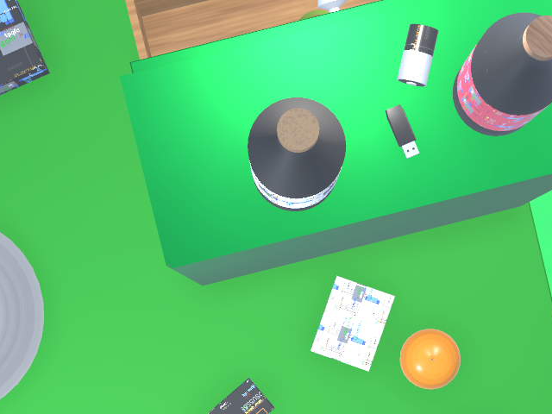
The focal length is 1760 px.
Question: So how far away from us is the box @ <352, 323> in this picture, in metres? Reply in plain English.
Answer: Maybe 2.11 m.

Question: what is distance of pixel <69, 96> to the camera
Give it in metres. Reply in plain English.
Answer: The camera is 2.15 m from pixel <69, 96>.

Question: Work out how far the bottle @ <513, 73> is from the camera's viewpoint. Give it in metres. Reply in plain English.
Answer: Close to 1.32 m.

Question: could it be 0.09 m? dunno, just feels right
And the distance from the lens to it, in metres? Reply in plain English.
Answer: About 1.32 m.

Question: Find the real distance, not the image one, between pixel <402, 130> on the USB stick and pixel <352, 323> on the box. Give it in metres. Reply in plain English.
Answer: About 0.61 m apart.

